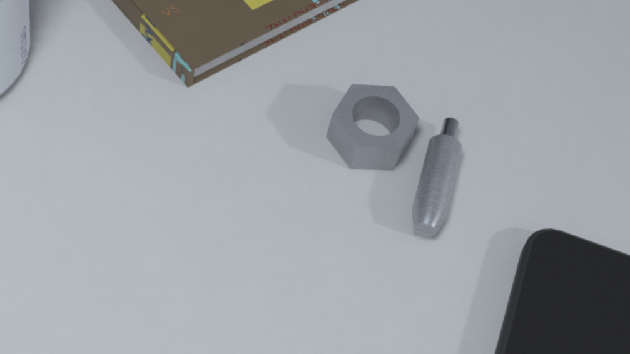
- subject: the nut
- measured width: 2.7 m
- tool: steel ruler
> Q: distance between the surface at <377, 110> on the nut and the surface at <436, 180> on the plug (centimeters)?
3.6 centimetres
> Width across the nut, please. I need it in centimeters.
About 2.7 centimetres, going by the photo. Is 2.7 m a typo?
